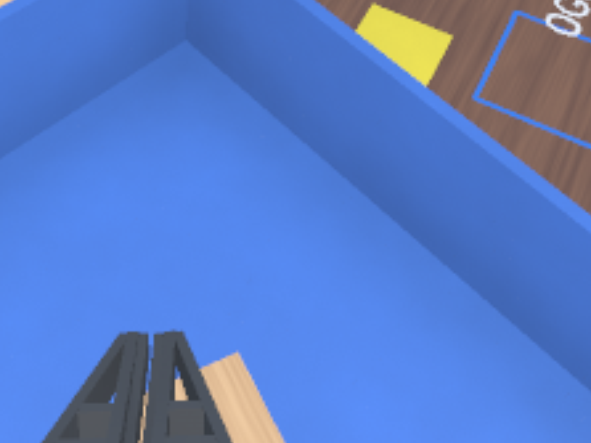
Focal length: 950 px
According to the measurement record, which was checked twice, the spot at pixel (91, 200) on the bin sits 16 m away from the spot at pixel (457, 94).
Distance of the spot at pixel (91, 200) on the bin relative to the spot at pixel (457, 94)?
That 16 m doesn't fit this picture. I'd estimate 16 cm.

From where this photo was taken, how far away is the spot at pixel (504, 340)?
33 cm

